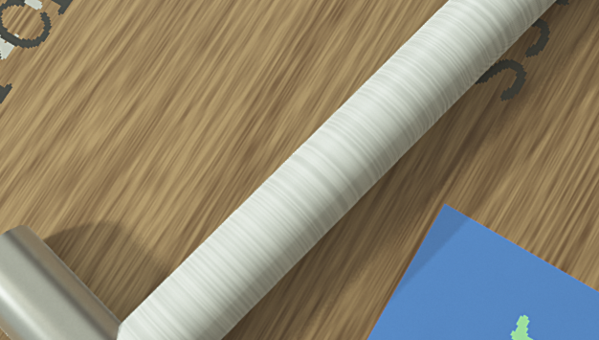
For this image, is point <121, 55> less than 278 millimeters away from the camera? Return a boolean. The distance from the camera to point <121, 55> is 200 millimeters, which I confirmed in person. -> true
